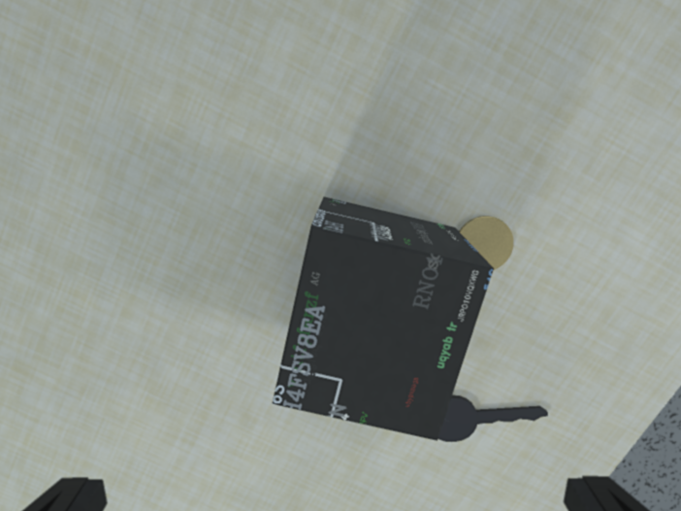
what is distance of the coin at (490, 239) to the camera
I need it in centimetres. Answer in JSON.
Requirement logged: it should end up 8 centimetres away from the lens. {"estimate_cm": 21}
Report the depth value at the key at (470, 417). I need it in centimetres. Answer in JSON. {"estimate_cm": 23.1}
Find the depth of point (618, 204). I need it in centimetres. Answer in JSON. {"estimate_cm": 20.6}
